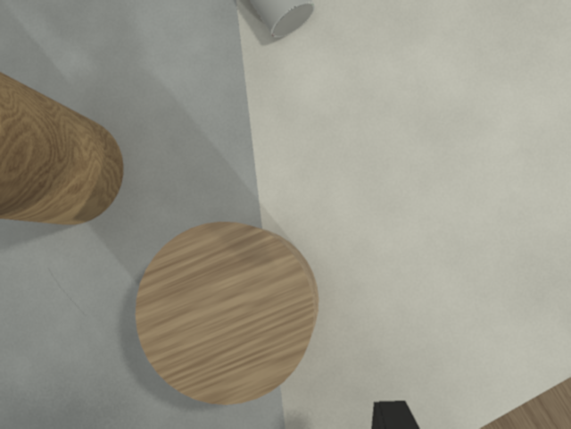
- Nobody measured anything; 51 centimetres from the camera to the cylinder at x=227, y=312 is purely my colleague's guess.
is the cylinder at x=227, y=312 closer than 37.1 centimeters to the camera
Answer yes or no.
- yes
